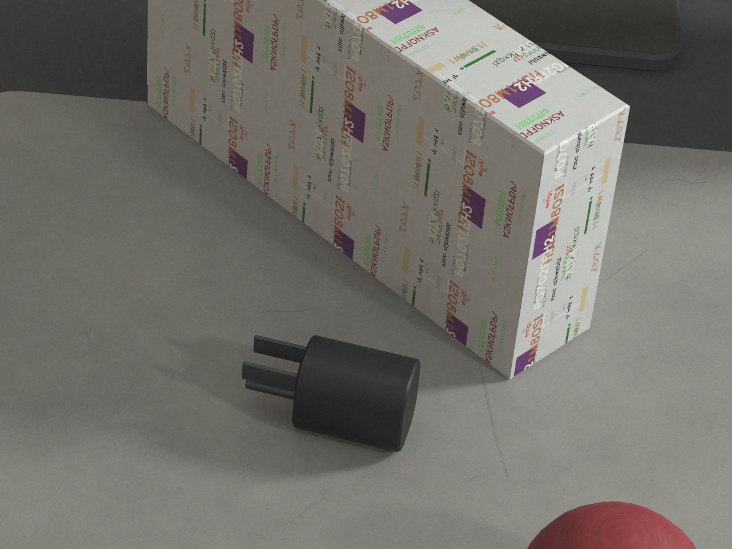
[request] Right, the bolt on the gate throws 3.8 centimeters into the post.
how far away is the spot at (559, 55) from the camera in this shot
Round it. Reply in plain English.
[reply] The camera sees the spot at (559, 55) at a depth of 93 centimeters.
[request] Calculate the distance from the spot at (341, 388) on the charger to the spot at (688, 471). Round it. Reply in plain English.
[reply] The 3D distance between the spot at (341, 388) on the charger and the spot at (688, 471) comes to 12 centimeters.
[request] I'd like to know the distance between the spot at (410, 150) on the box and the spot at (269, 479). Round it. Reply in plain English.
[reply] Measured point to point, the spot at (410, 150) on the box and the spot at (269, 479) are 12 centimeters apart.
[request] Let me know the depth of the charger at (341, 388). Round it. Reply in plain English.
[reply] The distance between the lens and the charger at (341, 388) is 75 centimeters.
